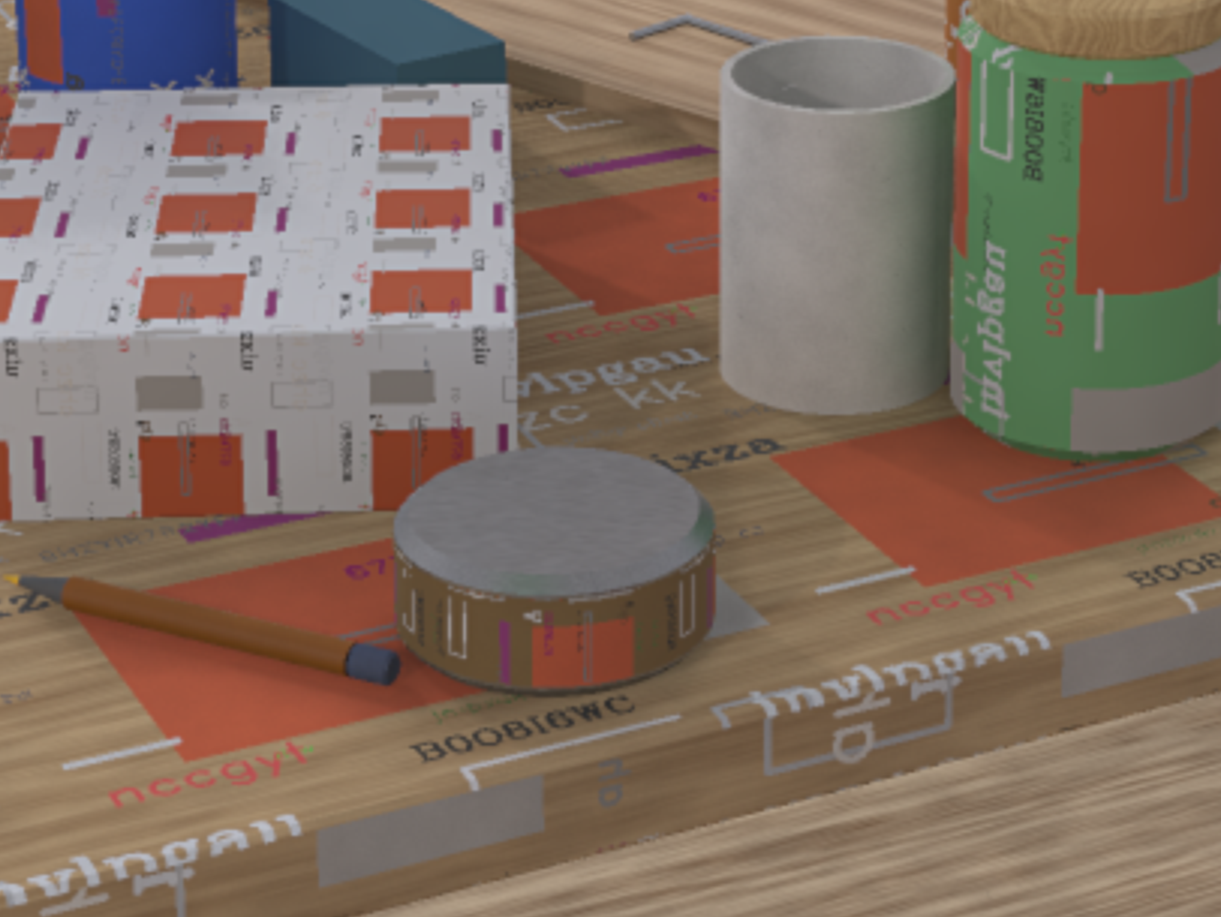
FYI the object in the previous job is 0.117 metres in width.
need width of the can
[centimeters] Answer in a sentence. I'd estimate 8.3 cm.
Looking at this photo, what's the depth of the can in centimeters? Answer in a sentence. The can sits about 101.2 cm away.
